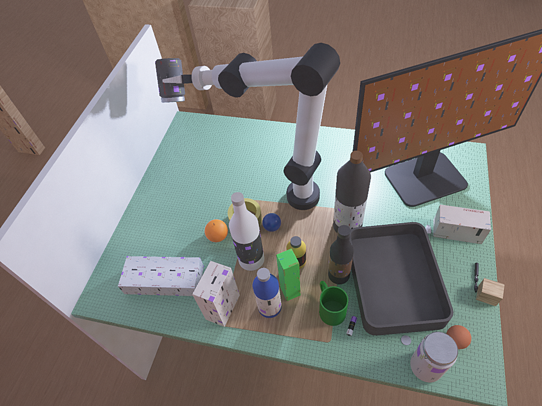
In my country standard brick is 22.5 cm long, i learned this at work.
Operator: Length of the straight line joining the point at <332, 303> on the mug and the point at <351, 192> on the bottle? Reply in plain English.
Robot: Straight line: 30.4 cm.
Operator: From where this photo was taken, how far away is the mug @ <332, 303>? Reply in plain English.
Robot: I'd estimate 113.4 cm.
